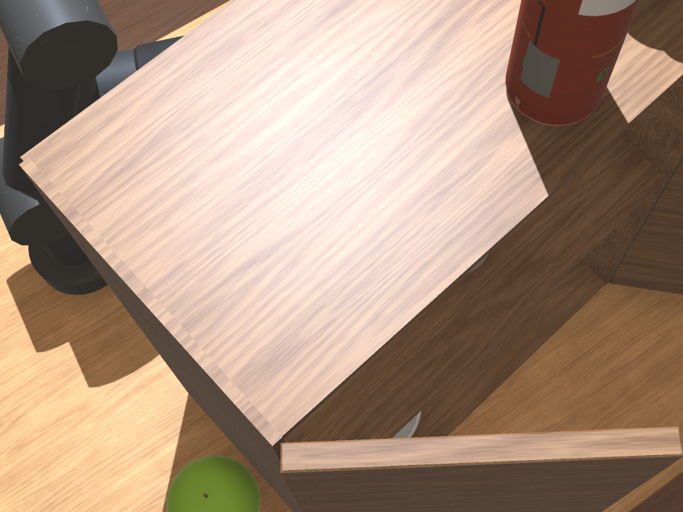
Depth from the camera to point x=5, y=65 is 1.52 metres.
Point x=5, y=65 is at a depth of 1.52 metres.
